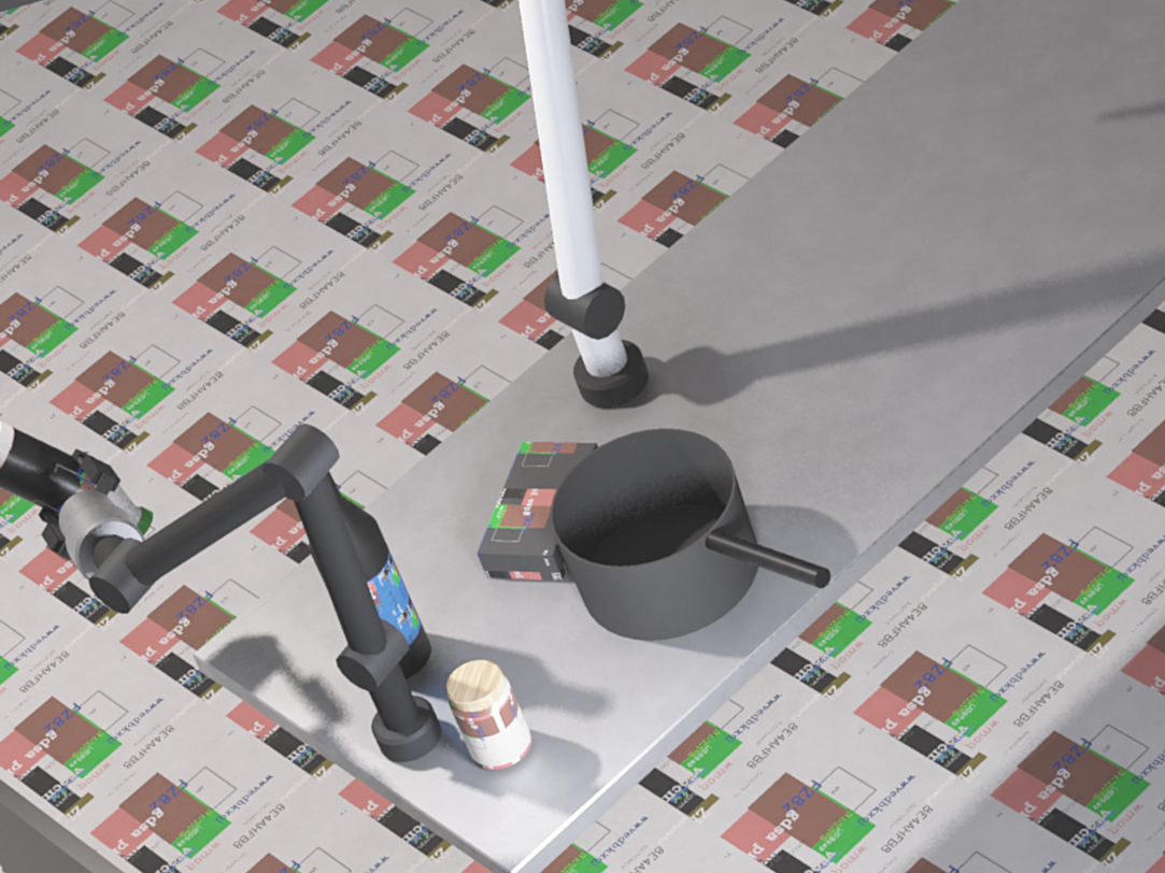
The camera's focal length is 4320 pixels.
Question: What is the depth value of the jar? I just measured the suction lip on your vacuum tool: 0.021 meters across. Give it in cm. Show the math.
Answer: Actual size ≈ 11.6 cm
Edge pixels: (465, 663), (509, 765)
Apparent size = √((509 - 465)² + (765 - 663)²) = 111 px
Depth = focal length × actual size / apparent size = 4320 × 11.6 / 111 = 451.5 cm
